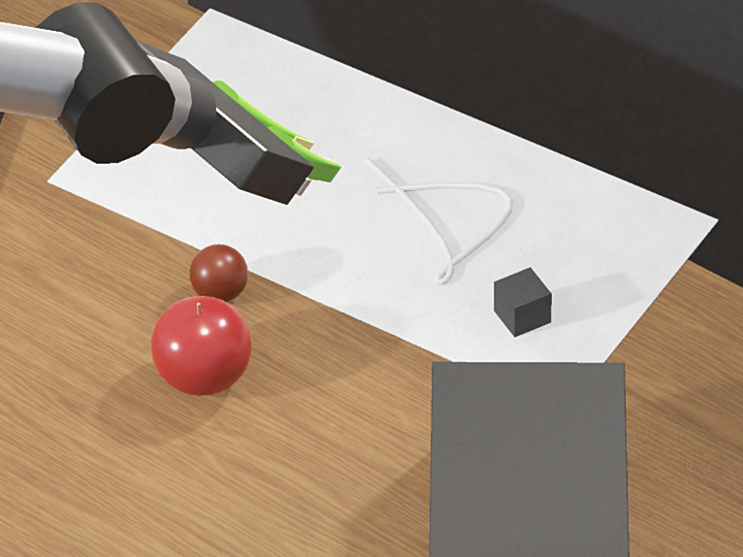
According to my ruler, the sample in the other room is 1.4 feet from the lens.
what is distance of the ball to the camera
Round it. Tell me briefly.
I'd estimate 12 feet.

